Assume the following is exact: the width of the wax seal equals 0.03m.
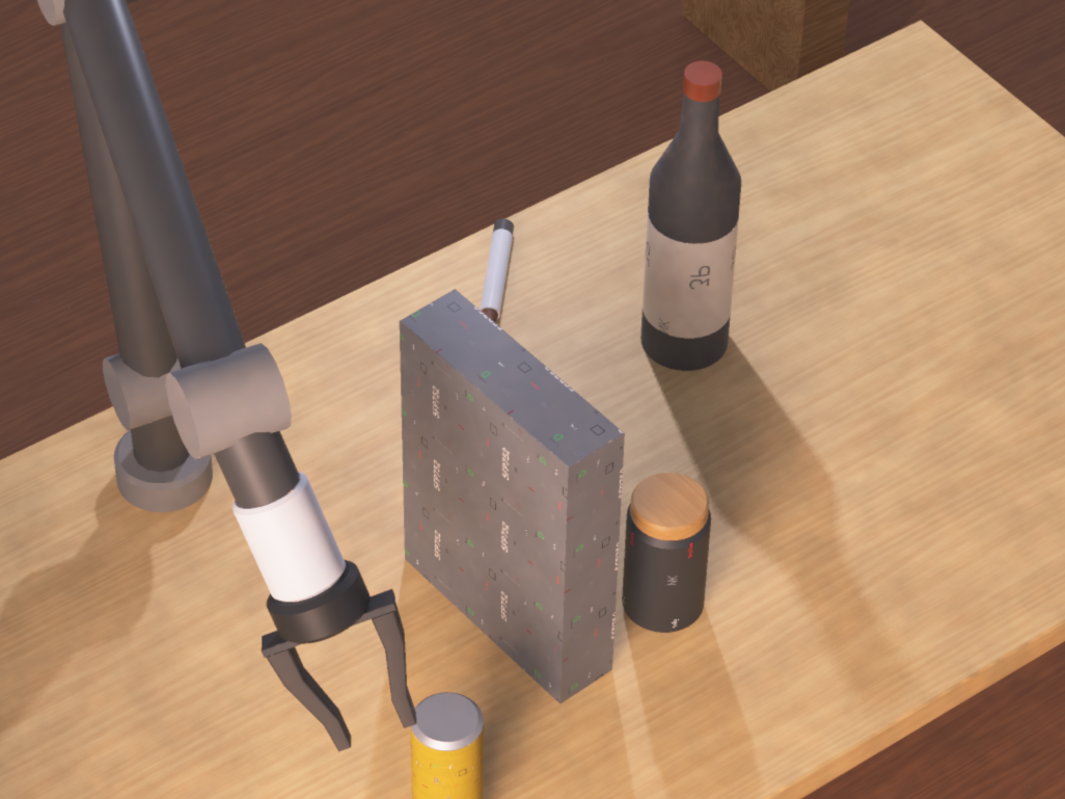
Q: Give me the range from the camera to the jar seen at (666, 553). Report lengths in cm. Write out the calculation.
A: Real size ≈ 6.4 cm
Edges: (625, 550), (707, 554)
Apparent size = √((707 - 625)² + (554 - 550)²) = 82 px
Focal length ≈ 3150 px
Depth = focal length × real size / apparent size = 3150 × 6.4 / 82 = 245.9 cm
